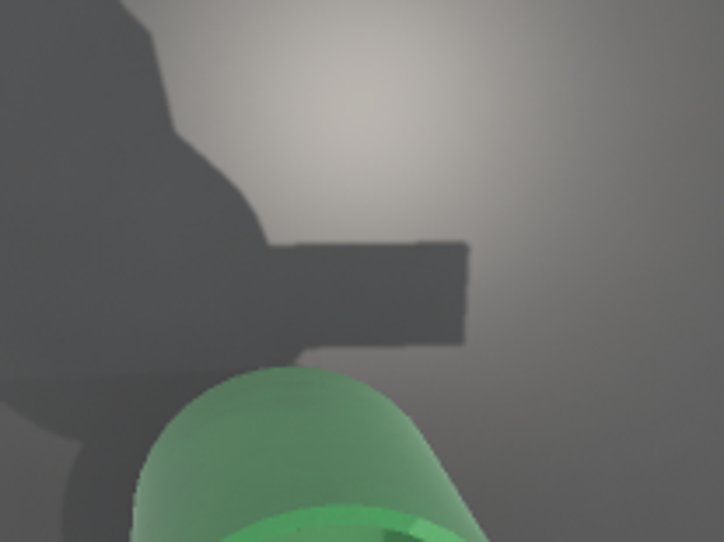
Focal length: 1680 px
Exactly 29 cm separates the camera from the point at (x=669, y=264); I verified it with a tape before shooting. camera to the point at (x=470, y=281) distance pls Relative to the camera, the point at (x=470, y=281) sits at a depth of 28.7 cm.
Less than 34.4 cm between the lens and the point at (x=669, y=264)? yes
